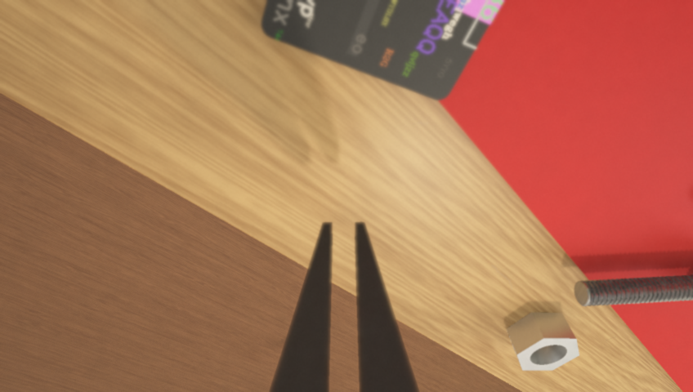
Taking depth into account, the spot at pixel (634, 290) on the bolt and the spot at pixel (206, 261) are 1.3 m apart.
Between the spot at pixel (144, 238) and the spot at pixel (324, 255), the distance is 1.3 m.
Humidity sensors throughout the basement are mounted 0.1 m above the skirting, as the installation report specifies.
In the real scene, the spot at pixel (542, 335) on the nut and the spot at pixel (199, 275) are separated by 1.33 m, point to point.
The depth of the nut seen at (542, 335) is 0.18 m.
